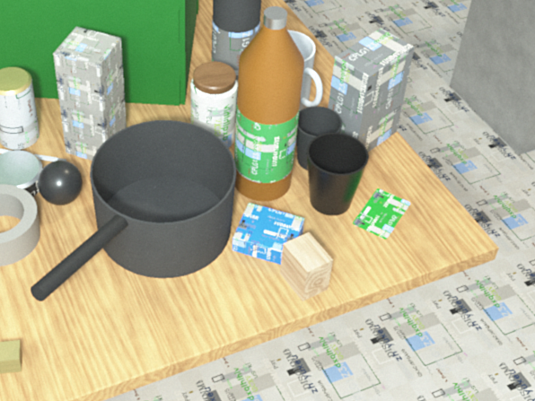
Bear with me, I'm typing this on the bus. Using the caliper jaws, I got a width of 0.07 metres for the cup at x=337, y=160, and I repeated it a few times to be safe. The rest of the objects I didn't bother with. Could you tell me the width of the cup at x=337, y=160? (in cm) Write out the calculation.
Physical size = 7.0 cm (from the question)
So the width is 7.0 cm.
